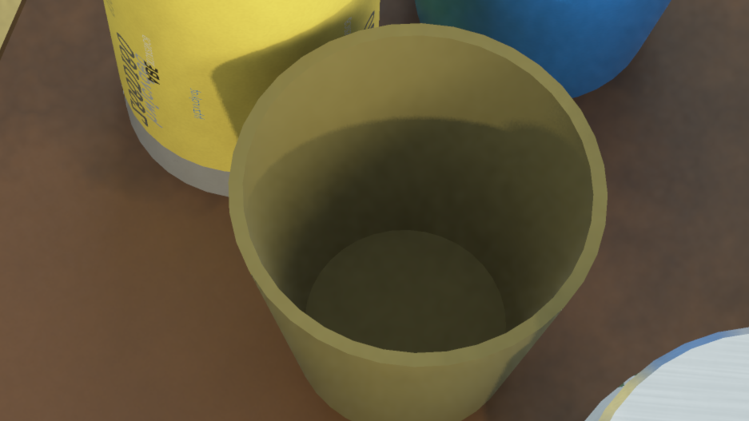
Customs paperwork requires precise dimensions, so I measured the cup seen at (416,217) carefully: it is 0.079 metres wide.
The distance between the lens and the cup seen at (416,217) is 0.476 metres.
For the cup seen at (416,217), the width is 0.079 metres.
